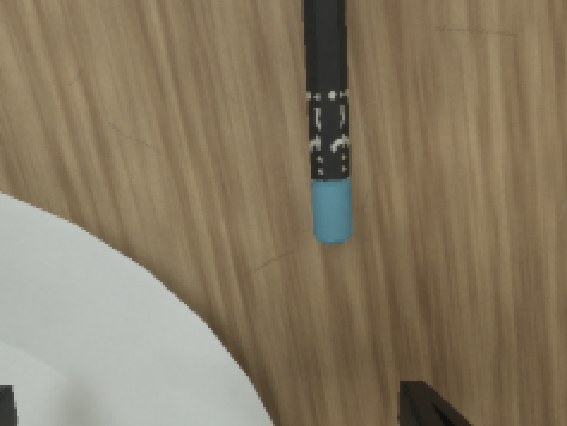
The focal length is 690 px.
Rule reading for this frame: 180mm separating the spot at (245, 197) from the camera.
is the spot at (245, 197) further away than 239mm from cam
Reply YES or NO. NO
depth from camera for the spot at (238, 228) 182mm
